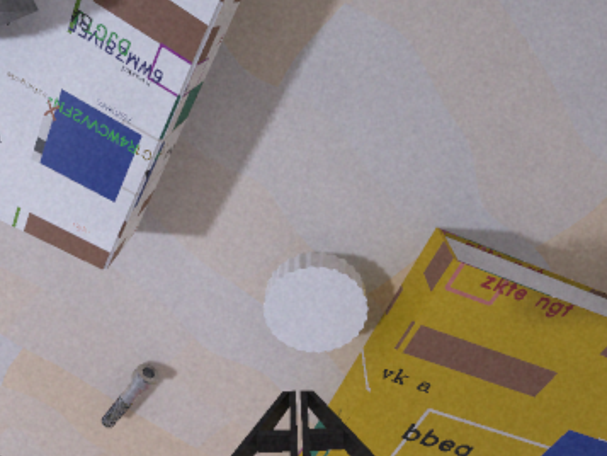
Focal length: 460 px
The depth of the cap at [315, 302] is 19.1 centimetres.
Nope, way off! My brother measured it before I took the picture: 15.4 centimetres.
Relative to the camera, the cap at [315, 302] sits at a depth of 15.4 centimetres.
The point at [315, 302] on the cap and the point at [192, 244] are 4.6 centimetres apart.
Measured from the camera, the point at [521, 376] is 15 centimetres away.
